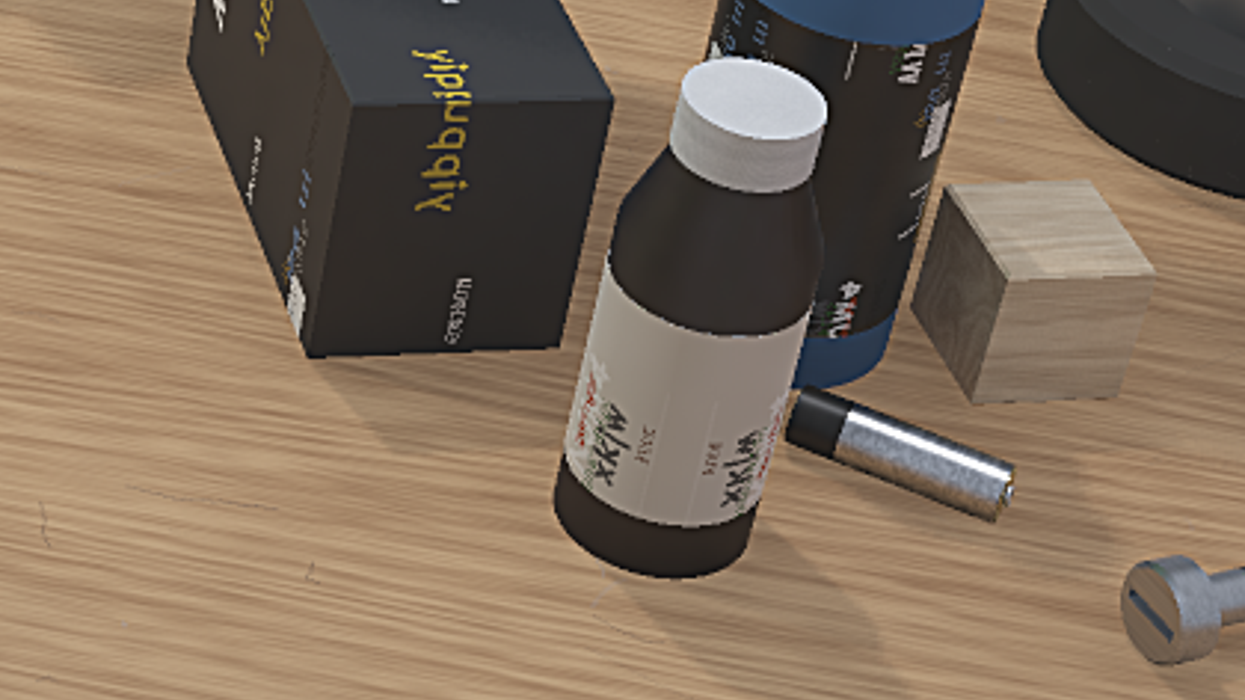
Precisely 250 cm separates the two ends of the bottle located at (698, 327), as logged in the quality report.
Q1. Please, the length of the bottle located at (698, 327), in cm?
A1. Roughly 12 cm. The 250 cm figure must have the wrong number or unit.

